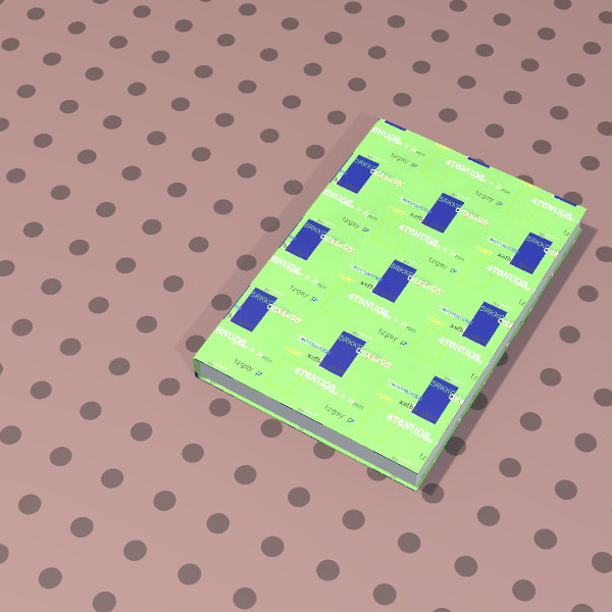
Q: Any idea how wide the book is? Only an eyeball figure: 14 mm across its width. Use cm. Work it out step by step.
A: Distance ≈ 80.3 cm
Endpoints: (293, 230), (498, 360)
Size in the image = √((498 − 293)² + (360 − 230)²) = 243 px
Focal length ≈ 1480 px
Real size = distance × size in the image ÷ focal length = 80.3 × 243 ÷ 1480 = 13.2 cm
